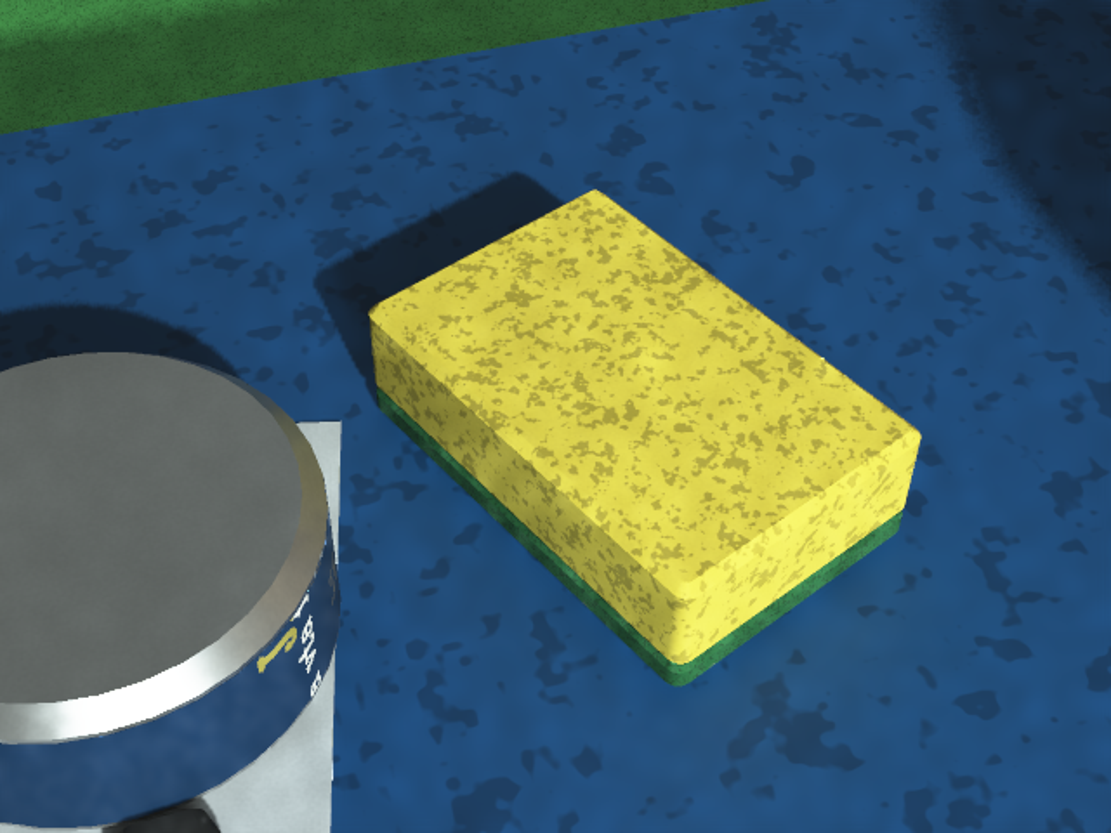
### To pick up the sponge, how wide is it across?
~64 mm

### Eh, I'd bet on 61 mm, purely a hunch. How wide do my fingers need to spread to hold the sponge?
~64 mm

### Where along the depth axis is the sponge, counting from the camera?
~311 mm

